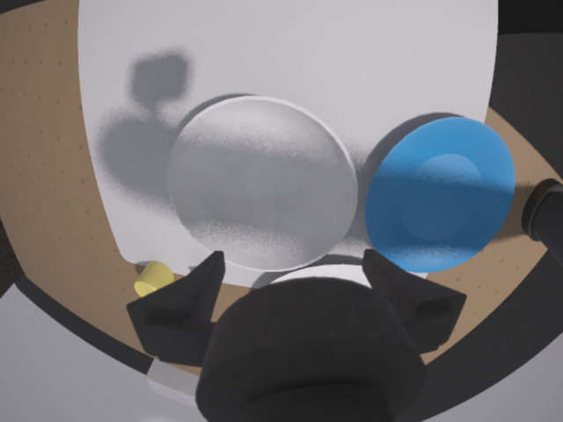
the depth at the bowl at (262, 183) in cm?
~25.1 cm
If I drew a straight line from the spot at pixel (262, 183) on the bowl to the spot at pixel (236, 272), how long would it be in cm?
~14 cm
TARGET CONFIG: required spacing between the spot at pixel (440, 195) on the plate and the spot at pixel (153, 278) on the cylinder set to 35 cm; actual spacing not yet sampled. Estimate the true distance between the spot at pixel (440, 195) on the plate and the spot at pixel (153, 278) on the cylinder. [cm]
~37.5 cm
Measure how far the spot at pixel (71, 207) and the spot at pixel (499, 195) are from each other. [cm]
~60.3 cm
